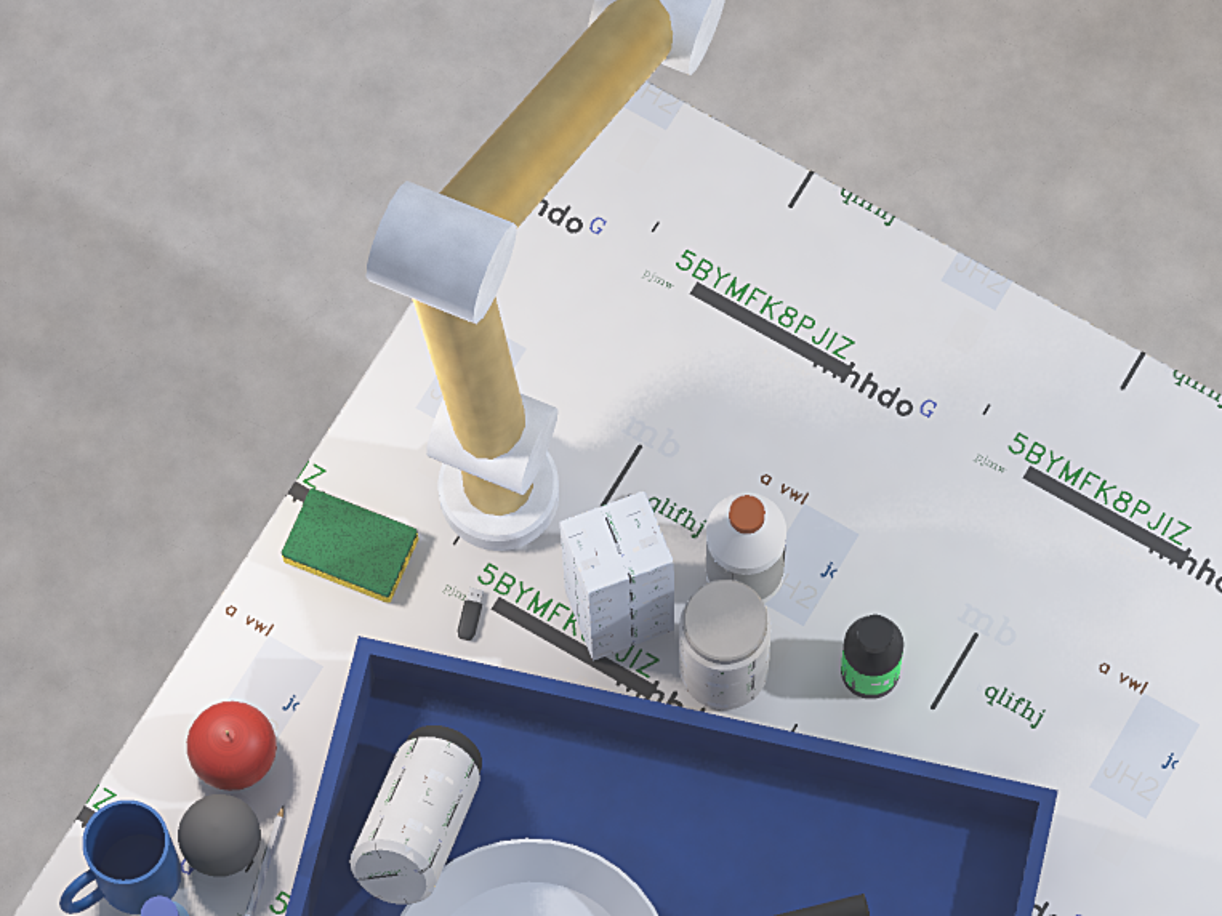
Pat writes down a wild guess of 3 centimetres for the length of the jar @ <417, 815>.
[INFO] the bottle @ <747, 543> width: 6 centimetres.
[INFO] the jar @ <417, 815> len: 16 centimetres.
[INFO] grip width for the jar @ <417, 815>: 7 centimetres.
